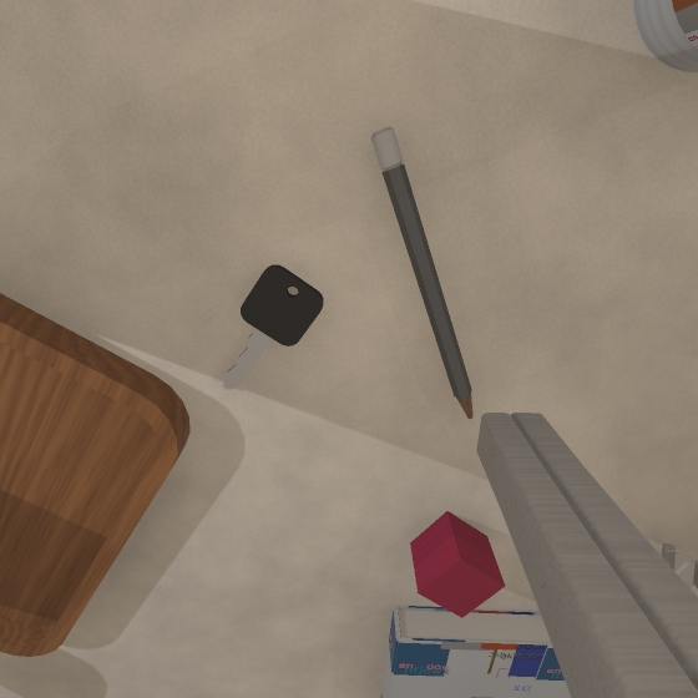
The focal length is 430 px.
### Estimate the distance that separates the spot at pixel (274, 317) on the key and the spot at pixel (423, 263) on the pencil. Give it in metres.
0.054 m

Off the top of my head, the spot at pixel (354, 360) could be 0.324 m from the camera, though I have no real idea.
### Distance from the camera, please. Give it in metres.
0.162 m

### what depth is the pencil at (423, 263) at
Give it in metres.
0.14 m

